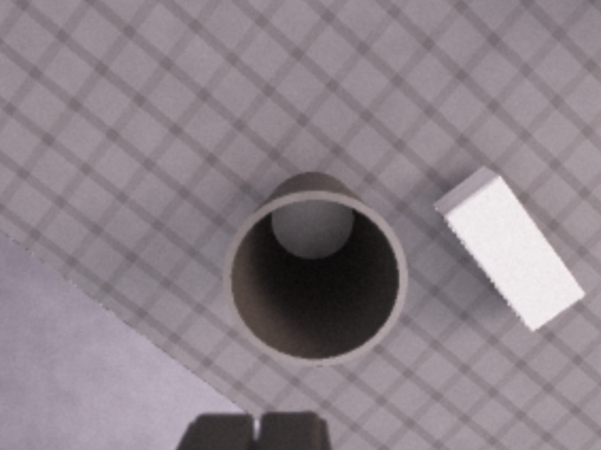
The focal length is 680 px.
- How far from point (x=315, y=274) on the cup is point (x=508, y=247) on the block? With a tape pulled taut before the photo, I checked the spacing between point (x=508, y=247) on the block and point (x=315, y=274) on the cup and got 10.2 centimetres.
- 10.2 centimetres.
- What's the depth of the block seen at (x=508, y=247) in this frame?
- ~35.1 centimetres.
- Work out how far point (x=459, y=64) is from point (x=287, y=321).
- ~16.6 centimetres.
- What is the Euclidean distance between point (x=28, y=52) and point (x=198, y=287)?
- ~15.2 centimetres.
